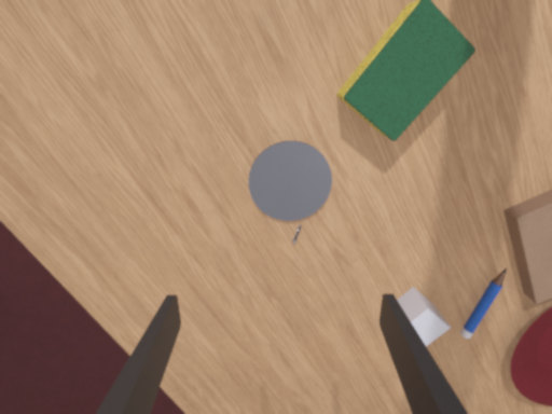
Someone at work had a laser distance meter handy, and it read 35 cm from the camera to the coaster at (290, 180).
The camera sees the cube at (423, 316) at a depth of 38 cm.
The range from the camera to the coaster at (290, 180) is 35 cm.
